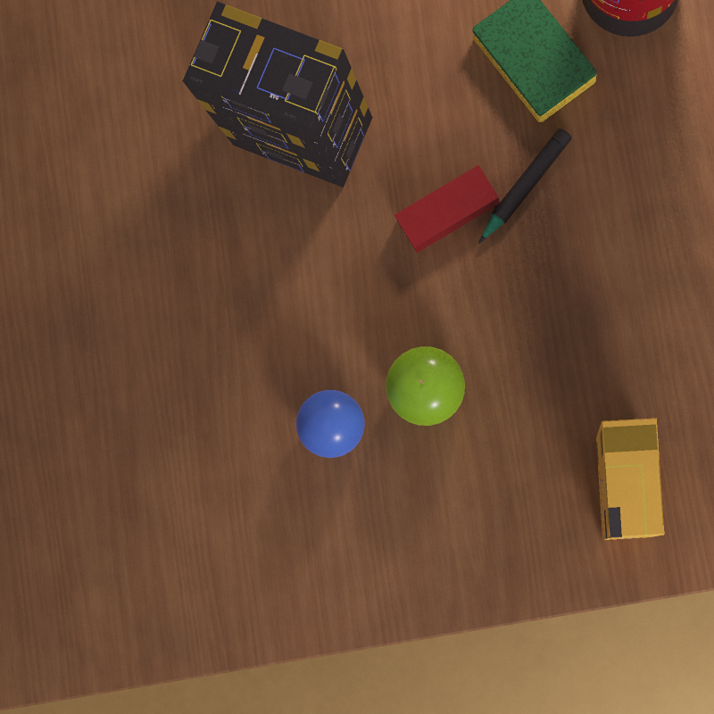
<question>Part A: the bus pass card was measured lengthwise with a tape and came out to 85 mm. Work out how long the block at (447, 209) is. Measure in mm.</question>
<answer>About 83 mm</answer>
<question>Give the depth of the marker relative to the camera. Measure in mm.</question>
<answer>About 1323 mm</answer>
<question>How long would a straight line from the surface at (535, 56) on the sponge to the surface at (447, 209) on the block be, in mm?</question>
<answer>About 153 mm</answer>
